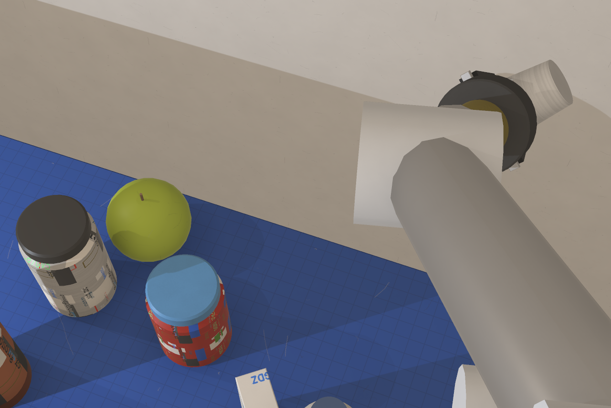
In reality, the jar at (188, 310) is 2.6 inches wide.
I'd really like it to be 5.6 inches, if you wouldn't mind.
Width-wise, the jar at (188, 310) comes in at 2.6 inches.
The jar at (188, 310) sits 31 inches from the camera.
